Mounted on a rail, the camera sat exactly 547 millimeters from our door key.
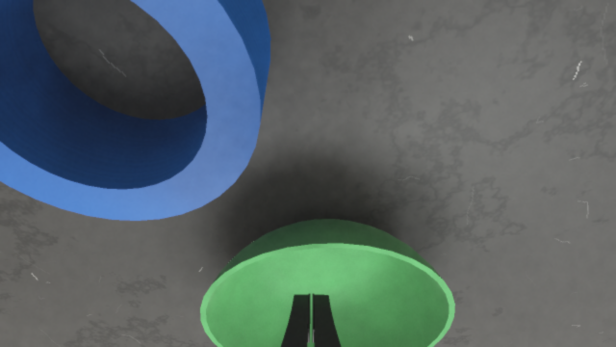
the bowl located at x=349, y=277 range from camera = 261 millimeters
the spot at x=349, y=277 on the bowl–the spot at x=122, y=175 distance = 159 millimeters
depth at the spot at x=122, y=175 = 156 millimeters
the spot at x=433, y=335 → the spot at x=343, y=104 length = 146 millimeters
